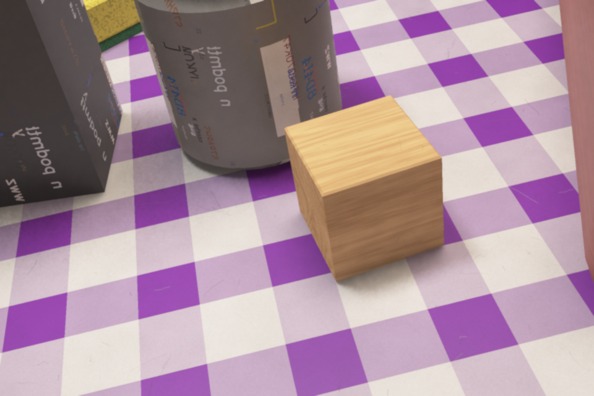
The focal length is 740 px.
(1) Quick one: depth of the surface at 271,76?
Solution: 12 inches.
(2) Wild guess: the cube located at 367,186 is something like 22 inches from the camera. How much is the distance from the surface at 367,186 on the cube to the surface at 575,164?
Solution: 4.3 inches.
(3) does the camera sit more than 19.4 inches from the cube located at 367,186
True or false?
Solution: False.
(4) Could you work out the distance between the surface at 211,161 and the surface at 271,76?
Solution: 2.1 inches.
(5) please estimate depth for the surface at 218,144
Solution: 12.9 inches.
